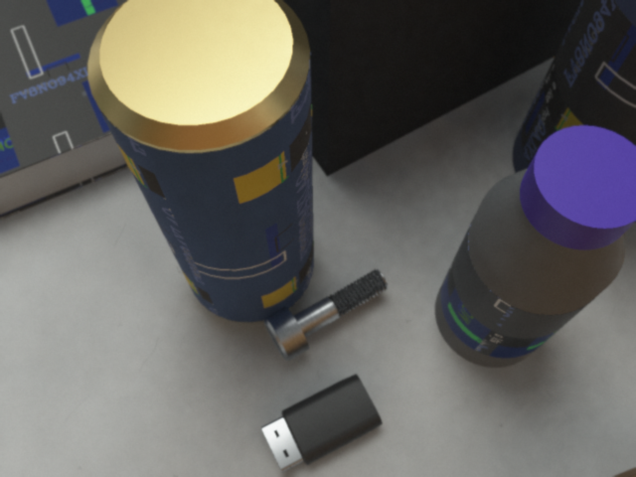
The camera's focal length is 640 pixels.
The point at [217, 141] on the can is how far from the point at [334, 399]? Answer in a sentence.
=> I'd say 0.128 m.
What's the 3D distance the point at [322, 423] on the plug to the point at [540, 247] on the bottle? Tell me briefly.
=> ~0.106 m
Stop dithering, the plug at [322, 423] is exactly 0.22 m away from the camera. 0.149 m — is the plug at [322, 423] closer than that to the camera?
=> no
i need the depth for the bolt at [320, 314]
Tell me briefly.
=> 0.233 m from the camera.
